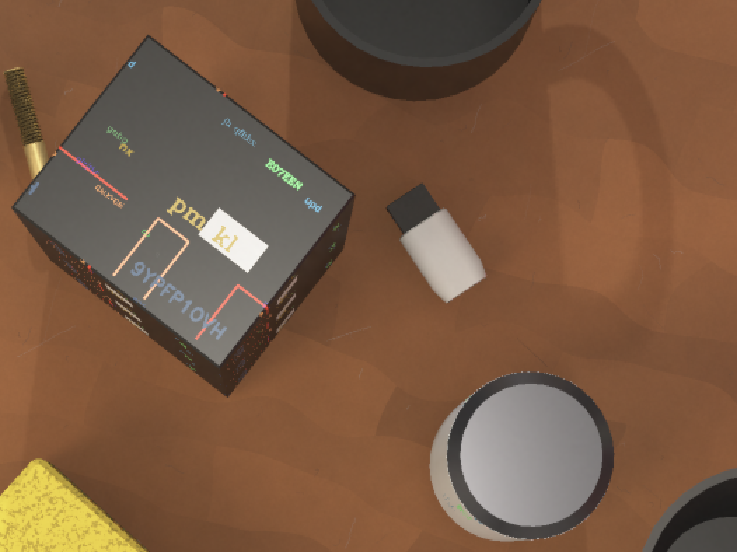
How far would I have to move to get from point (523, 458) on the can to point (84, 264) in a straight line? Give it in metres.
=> The vector from point (523, 458) on the can to point (84, 264) has a length of 0.159m.
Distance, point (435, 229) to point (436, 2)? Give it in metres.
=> Between point (435, 229) and point (436, 2), the distance is 0.083m.
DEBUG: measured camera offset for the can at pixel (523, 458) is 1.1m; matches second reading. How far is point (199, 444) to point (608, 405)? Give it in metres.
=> Taking depth into account, point (199, 444) and point (608, 405) are 0.14m apart.
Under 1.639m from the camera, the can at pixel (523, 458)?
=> Yes.
